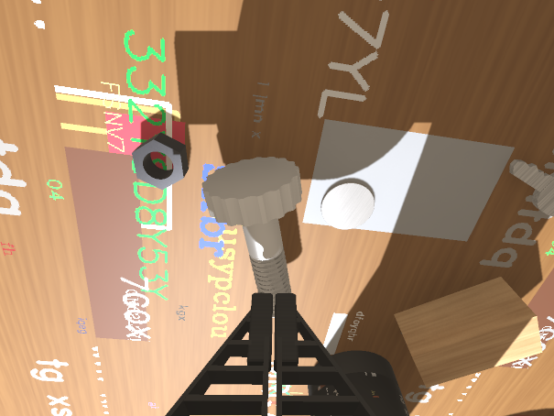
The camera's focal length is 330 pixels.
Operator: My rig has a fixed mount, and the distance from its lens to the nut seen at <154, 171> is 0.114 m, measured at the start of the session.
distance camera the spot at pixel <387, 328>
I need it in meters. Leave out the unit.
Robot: 0.161
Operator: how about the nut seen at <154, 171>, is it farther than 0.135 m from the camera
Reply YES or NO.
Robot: NO
